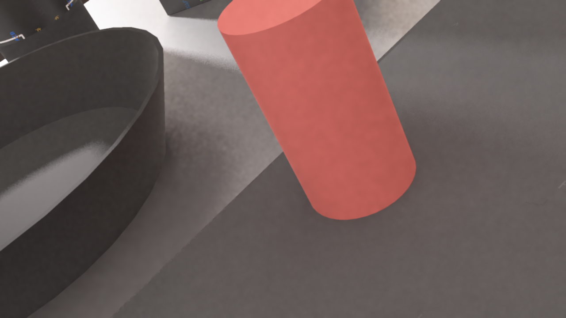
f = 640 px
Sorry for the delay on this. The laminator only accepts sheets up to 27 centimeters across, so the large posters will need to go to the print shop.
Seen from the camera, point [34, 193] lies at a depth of 36 centimeters.
